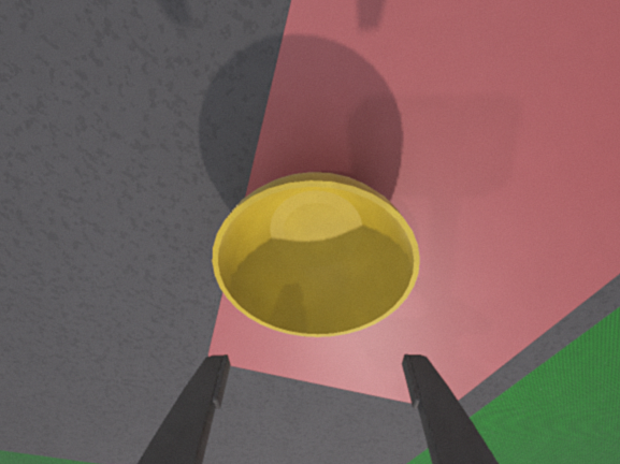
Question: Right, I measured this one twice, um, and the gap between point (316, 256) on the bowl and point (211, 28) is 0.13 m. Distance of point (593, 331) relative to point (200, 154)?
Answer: 1.74 m.

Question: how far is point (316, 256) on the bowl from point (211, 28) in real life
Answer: 0.13 m.

